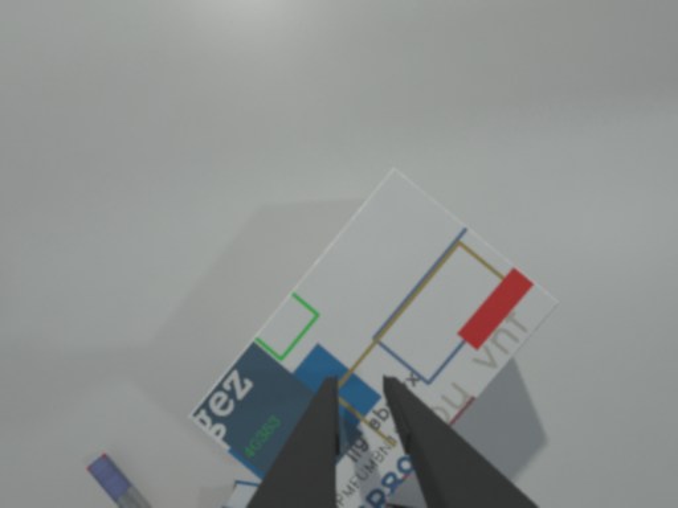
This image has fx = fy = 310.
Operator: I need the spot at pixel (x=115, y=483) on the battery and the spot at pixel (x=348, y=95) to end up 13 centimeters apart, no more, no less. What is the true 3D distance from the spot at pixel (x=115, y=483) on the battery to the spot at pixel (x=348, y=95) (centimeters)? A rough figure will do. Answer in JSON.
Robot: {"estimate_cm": 27}
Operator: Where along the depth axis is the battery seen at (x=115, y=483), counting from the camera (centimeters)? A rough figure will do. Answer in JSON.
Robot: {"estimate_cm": 19}
